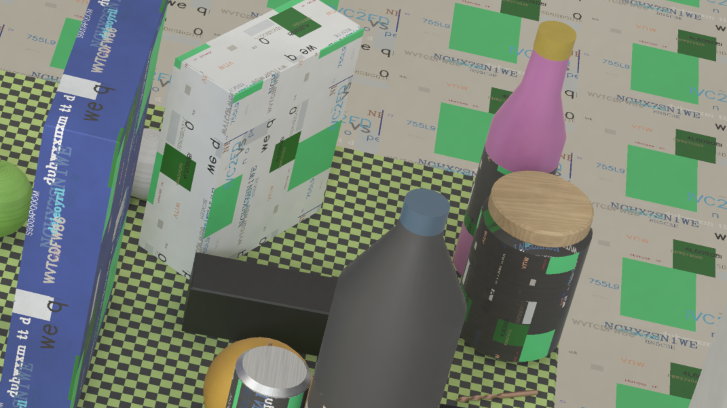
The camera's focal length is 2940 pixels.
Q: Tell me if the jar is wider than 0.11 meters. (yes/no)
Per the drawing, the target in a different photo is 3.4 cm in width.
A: No.
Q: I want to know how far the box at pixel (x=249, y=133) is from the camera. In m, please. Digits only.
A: 2.24
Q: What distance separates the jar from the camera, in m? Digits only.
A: 2.23
